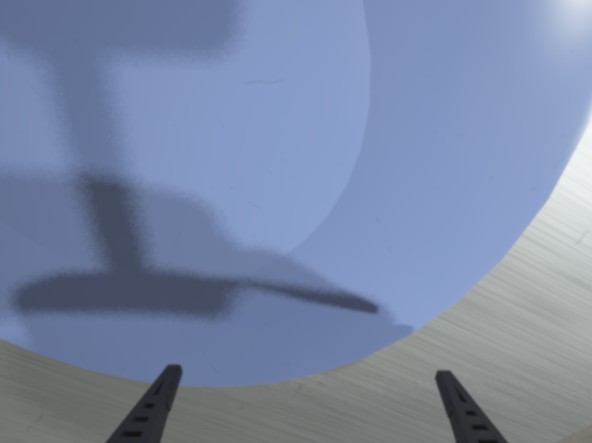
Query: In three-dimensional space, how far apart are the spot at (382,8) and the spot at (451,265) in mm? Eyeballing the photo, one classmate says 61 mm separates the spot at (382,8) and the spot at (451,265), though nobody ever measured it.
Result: 83 mm
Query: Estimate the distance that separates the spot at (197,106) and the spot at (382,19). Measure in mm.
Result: 58 mm
